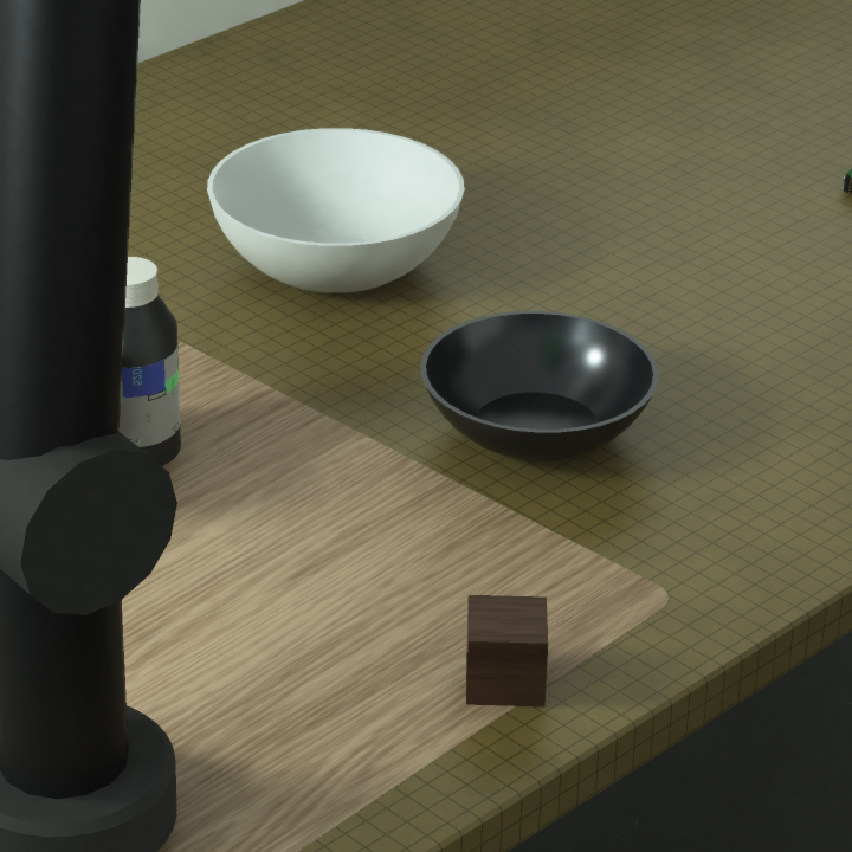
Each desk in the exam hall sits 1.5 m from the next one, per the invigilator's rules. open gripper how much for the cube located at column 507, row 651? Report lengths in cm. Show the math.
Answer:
Depth ≈ 130.3 cm
Endpoints: (466, 649), (547, 652)
Apparent size = sqrt((547 - 466)^2 + (652 - 649)^2) = 81 px
Focal length ≈ 2860 px
Real size = depth * apparent size / focal length = 130.3 * 81 / 2860 = 3.7 cm
